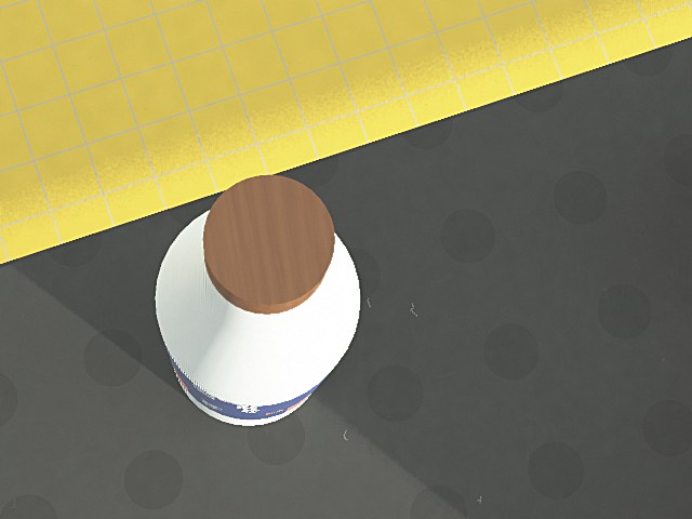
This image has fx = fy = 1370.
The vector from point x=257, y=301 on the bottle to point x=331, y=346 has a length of 84 millimeters.
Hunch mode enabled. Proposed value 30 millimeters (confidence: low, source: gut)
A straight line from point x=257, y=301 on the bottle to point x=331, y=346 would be 84 millimeters long.
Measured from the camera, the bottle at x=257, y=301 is 308 millimeters away.
